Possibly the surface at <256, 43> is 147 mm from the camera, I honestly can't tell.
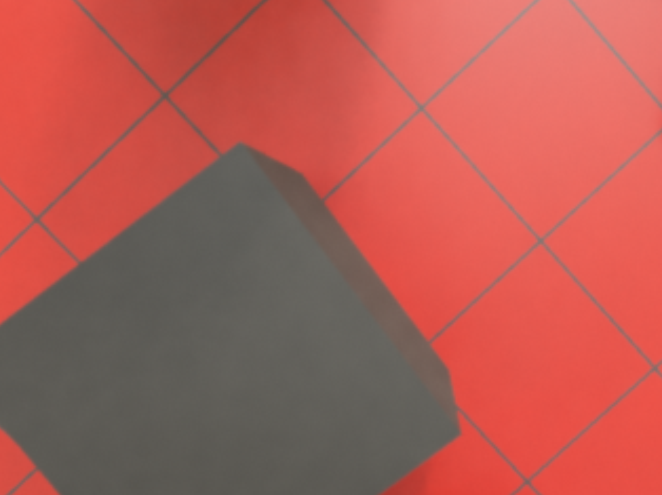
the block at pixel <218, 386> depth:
85 mm
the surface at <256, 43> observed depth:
125 mm
